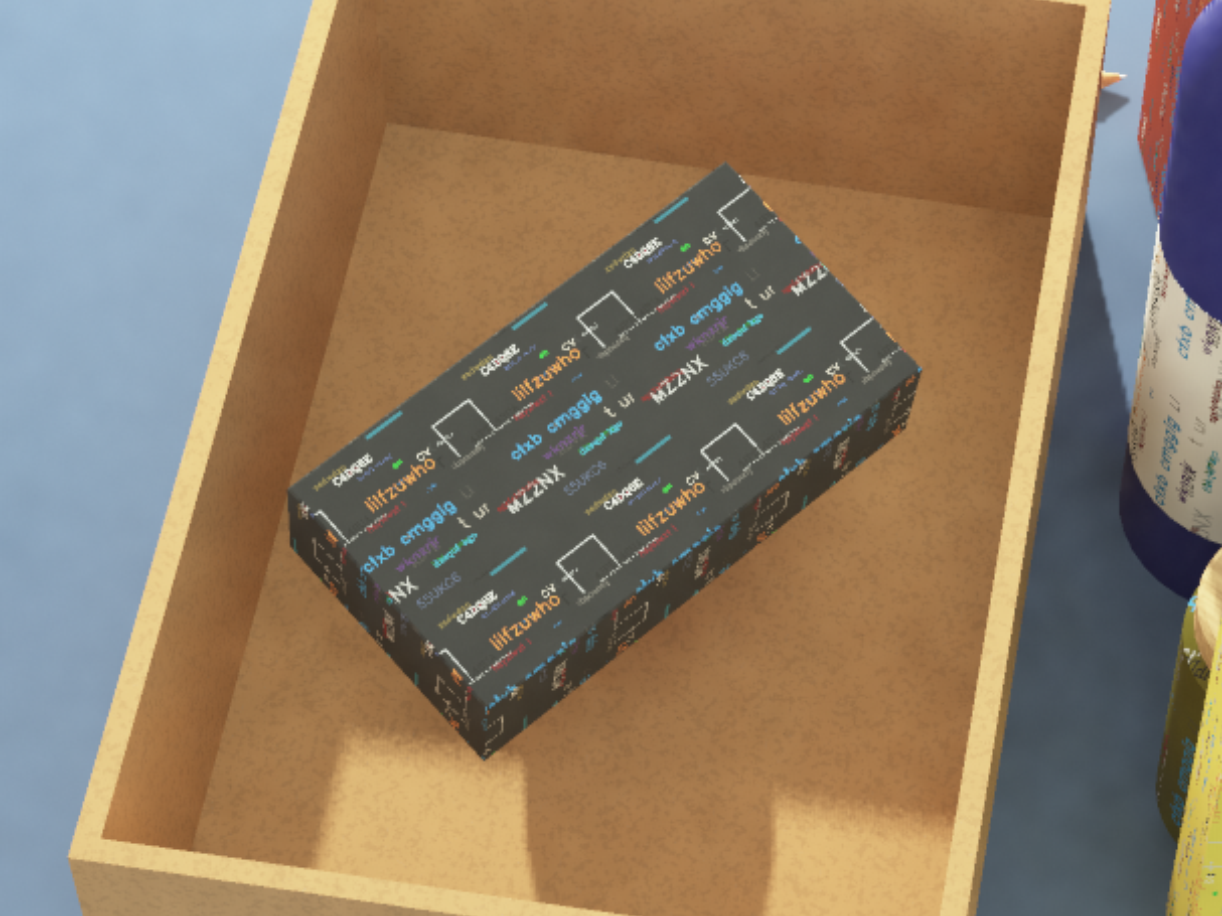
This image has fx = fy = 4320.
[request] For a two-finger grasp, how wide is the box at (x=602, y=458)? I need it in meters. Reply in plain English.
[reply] Maybe 0.1 metres.
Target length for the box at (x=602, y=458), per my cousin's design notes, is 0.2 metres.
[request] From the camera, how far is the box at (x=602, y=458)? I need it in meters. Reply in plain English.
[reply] Depth: 1.33 metres.
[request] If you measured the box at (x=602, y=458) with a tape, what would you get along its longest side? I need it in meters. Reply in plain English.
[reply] I'd put the box at (x=602, y=458) at 0.18 metres.
